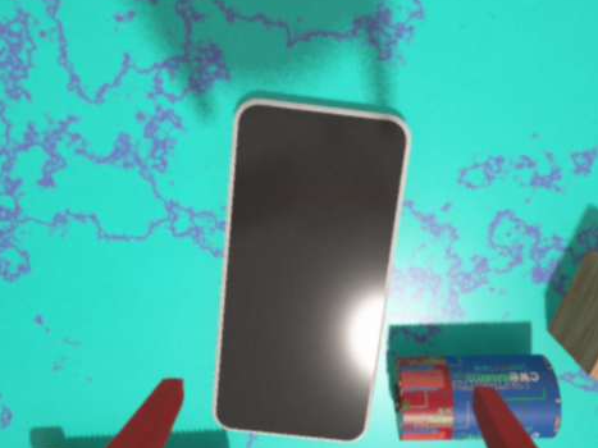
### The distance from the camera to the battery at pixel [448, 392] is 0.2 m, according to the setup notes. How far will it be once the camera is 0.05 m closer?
0.15 m.

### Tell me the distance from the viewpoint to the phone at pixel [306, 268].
0.216 m.

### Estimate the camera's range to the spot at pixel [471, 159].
0.21 m.

